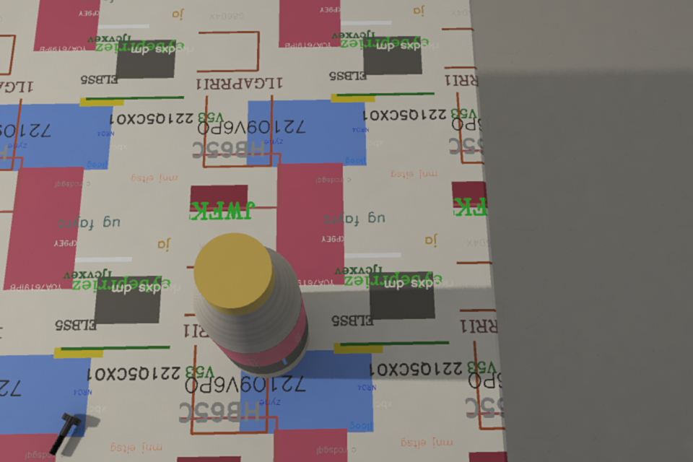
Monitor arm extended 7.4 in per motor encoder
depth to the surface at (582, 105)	46 in
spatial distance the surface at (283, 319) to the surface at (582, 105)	37.6 in
